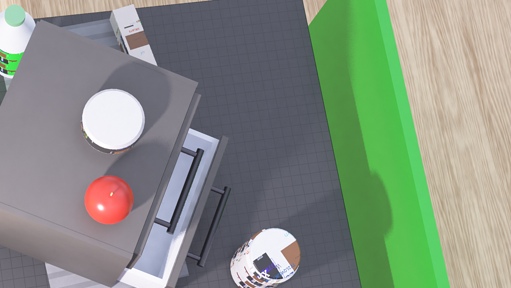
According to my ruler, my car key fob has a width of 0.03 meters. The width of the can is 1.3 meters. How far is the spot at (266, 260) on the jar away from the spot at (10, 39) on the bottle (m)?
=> Approx. 0.5 meters.
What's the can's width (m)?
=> It looks closer to 0.08 meters, so I'd double-check that 1.3 meters.
